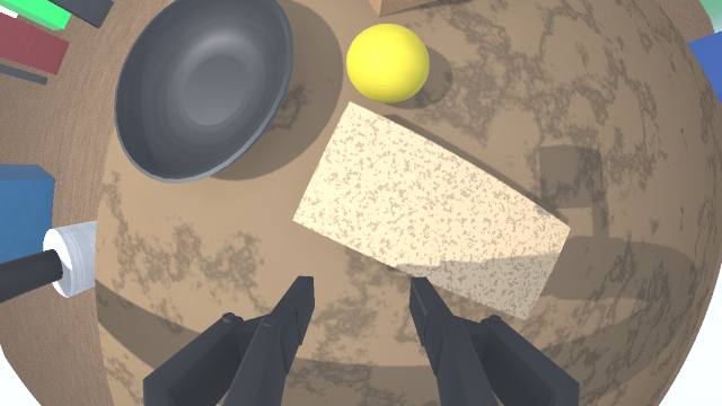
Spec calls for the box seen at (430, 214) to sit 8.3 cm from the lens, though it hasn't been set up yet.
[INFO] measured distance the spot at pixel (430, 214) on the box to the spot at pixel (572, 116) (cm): 19.7
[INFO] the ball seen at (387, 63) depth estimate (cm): 14.5
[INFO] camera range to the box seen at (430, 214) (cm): 15.7
